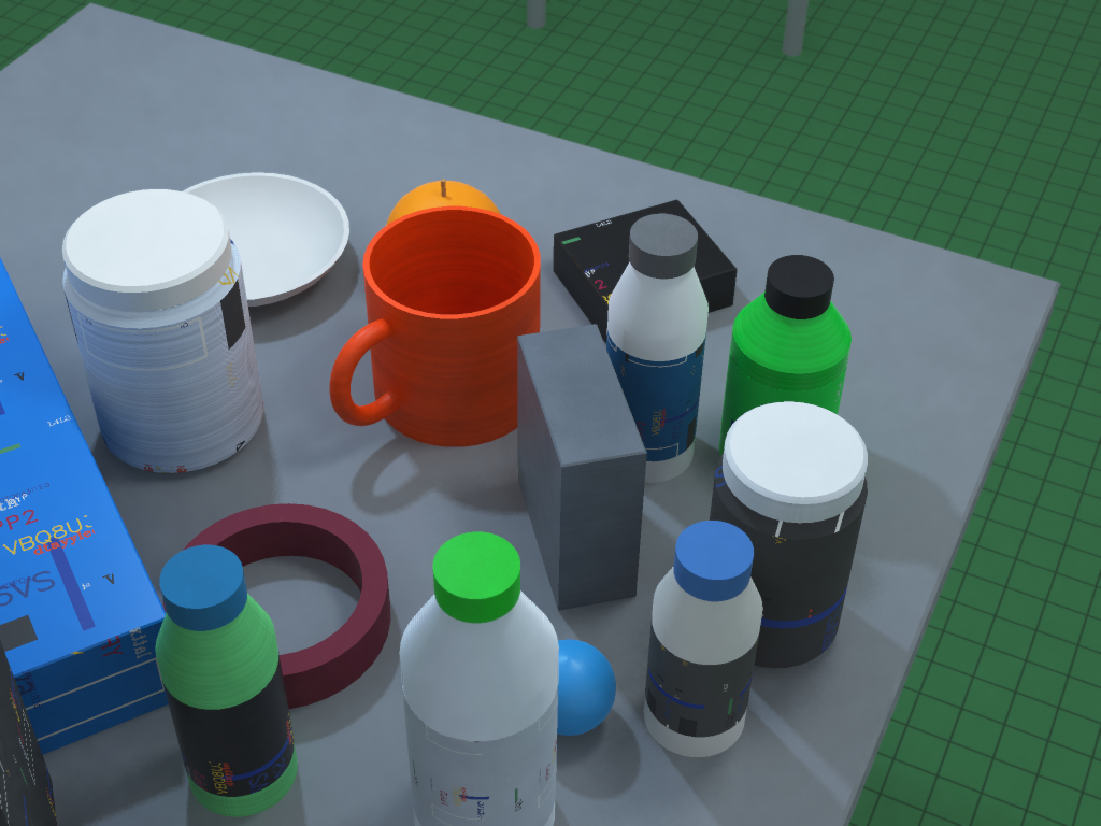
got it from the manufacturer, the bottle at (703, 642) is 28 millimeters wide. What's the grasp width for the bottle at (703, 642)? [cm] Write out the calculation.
Physical size = 2.8 cm (from the question)
So the width is 2.8 cm.
